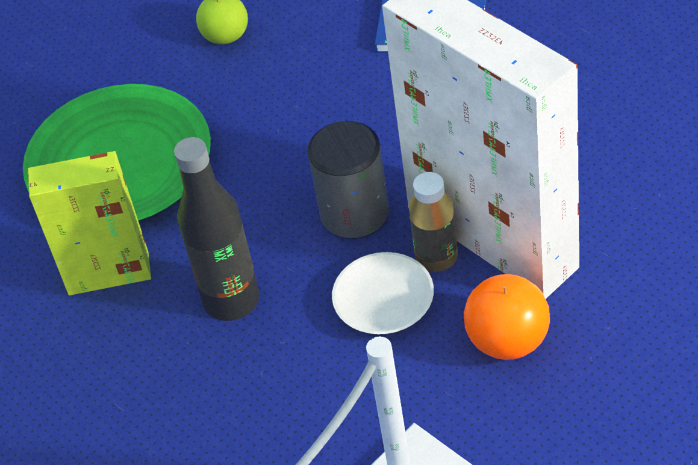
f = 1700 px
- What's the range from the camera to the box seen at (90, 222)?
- approx. 5.6 ft
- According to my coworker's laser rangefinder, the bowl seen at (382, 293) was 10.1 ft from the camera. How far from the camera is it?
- 10.1 ft
